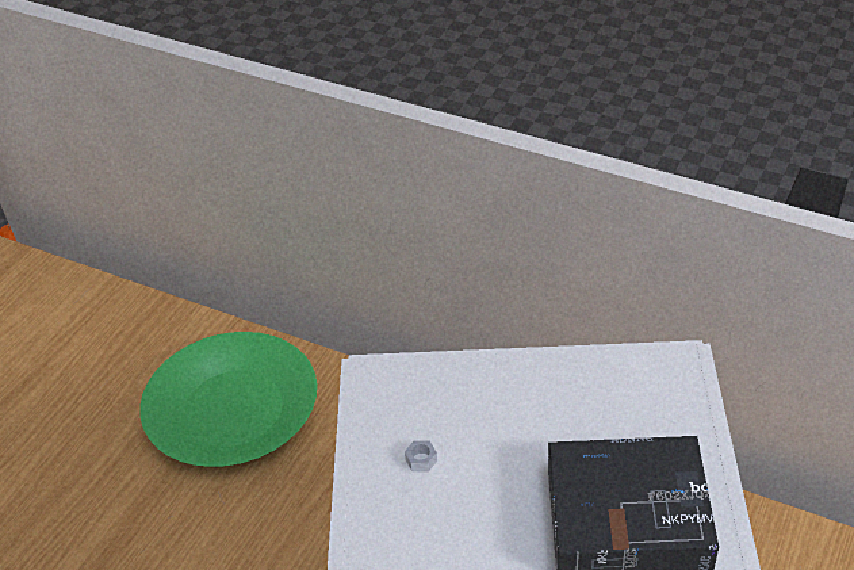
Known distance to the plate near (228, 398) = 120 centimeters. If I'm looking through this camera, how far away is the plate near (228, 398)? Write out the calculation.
Depth ≈ 120.0 cm (from the question)
There's nothing to calculate: the depth is 120.0 cm.
